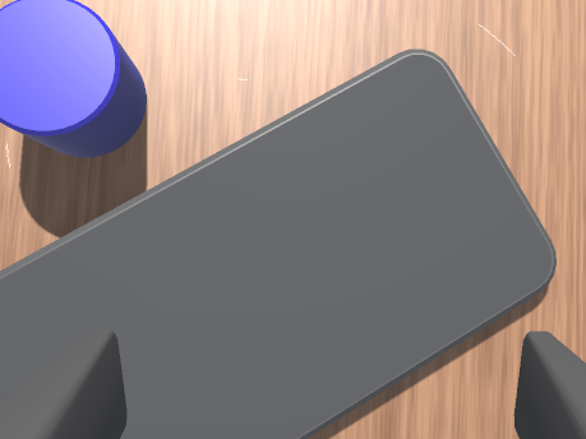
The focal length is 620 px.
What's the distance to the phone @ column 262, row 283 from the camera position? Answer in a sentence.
The camera depth at the phone @ column 262, row 283 is 14.4cm.
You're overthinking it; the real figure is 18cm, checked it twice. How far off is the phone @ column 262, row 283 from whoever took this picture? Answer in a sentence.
The camera sees the phone @ column 262, row 283 at a depth of 18cm.
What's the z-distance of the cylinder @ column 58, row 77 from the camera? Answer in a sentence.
The distance between the lens and the cylinder @ column 58, row 77 is 15.4cm.
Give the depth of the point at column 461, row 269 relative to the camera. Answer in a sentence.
The range from the camera to the point at column 461, row 269 is 18.3cm.
